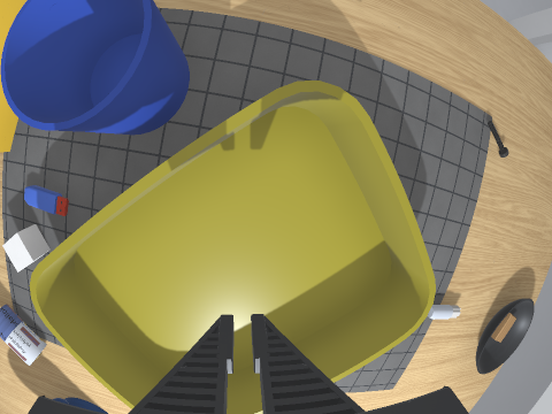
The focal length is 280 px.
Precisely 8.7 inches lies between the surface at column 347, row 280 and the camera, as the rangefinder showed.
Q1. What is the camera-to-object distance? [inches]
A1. 8.7 inches

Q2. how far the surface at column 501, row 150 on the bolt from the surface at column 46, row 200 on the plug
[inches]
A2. About 16.1 inches

